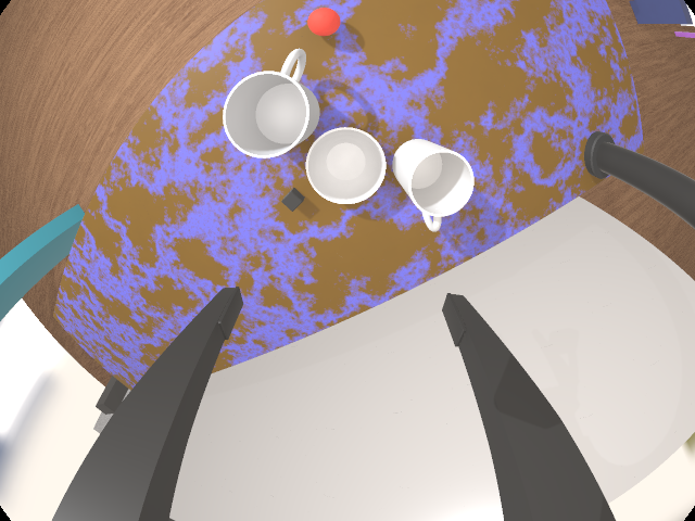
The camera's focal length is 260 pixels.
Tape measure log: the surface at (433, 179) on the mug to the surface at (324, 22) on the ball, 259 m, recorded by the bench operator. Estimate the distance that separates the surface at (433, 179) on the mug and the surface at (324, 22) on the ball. About 259 mm, going by the photo. Is 259 m a typo?
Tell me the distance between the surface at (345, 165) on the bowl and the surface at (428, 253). 197 mm
